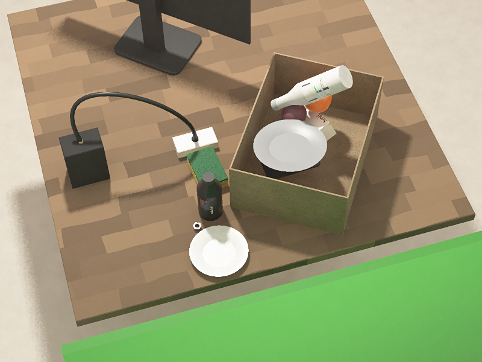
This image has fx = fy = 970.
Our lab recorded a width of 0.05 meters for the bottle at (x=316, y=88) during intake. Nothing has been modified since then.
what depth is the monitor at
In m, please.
2.51
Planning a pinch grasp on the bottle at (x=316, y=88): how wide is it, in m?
0.05
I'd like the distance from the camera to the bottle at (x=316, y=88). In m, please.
2.16
